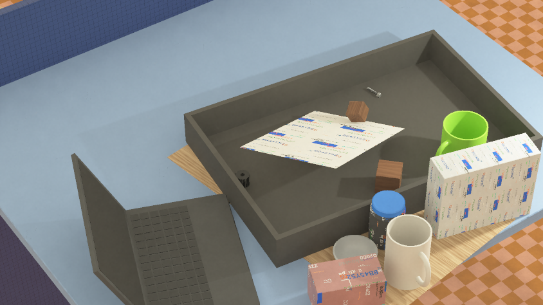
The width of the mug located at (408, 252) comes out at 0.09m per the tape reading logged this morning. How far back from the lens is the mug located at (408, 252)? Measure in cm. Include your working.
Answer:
Physical size ≈ 9.0 cm (from the question)
Endpoints: (384, 251), (429, 252)
Size in the image = √((429 − 384)² + (252 − 251)²) = 45 px
Focal length ≈ 1270 px
Depth = focal length × physical size / size in the image = 1270 × 9.0 / 45 = 254.0 cm
